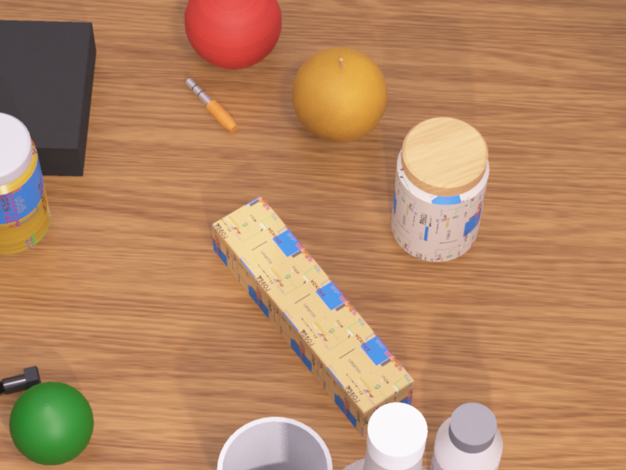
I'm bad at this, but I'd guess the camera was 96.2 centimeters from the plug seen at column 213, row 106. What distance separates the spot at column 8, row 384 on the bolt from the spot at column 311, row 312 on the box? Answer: 21.6 centimeters
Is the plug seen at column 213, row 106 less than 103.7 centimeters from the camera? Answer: no
